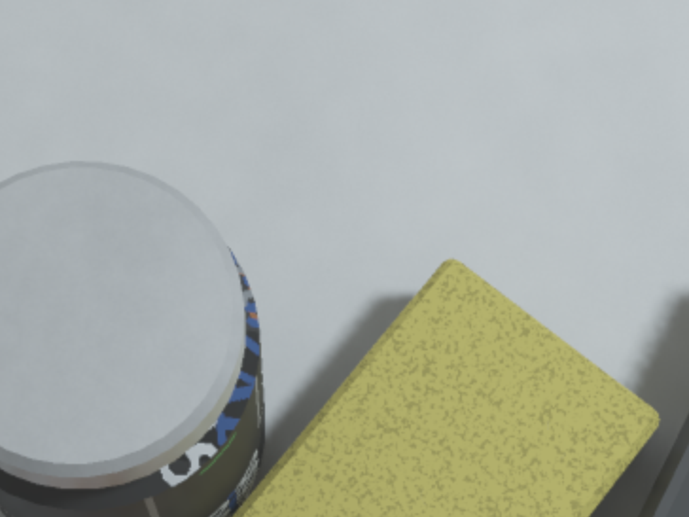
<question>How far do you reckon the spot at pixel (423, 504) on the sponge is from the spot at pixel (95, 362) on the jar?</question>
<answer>about 9.6 cm</answer>
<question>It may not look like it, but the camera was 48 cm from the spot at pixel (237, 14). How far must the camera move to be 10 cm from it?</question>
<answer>38 cm</answer>
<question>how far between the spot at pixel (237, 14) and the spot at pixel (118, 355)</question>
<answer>about 14.9 cm</answer>
